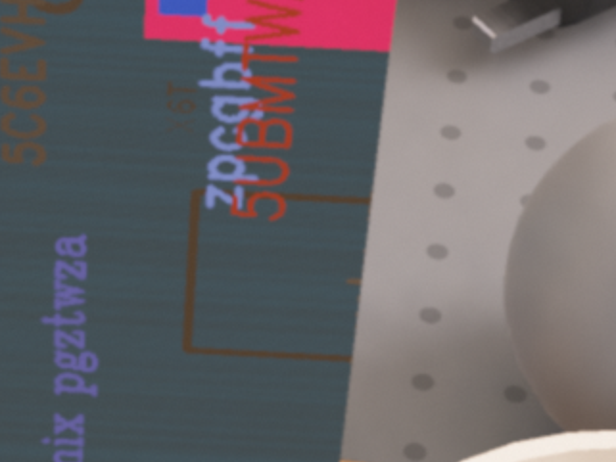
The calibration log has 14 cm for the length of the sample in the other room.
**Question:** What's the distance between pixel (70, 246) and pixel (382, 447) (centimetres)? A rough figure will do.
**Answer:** 18 cm

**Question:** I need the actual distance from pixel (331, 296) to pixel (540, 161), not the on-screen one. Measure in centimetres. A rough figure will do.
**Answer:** 22 cm

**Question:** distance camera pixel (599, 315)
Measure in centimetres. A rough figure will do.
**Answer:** 38 cm

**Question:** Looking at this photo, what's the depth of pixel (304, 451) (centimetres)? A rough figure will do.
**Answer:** 26 cm

